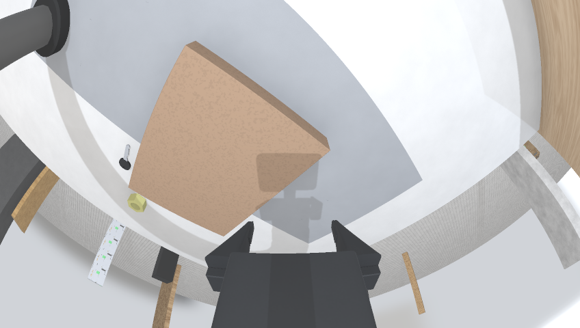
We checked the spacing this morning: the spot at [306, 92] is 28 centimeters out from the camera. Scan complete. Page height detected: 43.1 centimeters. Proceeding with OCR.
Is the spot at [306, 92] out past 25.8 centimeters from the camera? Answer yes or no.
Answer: Yes
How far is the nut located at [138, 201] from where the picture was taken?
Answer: Approximately 40.2 centimeters
